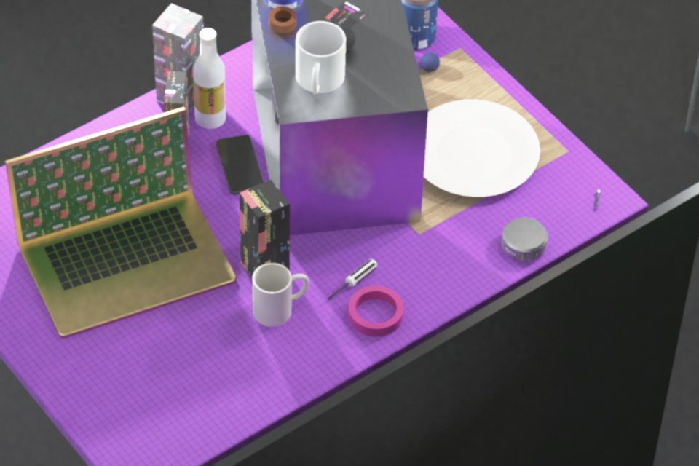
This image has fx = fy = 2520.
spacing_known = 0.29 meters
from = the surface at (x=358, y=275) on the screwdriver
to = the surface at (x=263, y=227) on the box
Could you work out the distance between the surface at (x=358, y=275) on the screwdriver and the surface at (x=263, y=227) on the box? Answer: 0.29 meters.
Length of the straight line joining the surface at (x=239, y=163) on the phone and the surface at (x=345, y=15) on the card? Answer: 0.48 meters.
